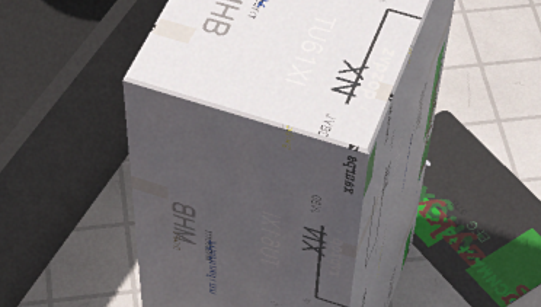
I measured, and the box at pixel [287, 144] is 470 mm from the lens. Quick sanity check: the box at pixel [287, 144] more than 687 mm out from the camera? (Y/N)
N

